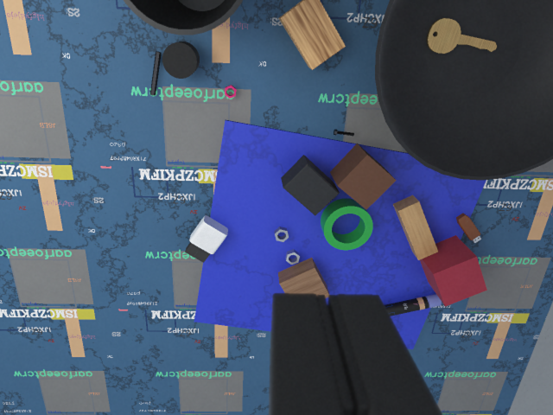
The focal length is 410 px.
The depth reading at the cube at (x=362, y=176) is 36 cm.
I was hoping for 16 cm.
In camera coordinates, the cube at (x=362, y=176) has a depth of 36 cm.
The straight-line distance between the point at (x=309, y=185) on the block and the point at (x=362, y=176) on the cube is 5 cm.
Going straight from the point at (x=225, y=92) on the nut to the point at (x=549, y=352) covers 192 cm.
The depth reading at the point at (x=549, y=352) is 172 cm.
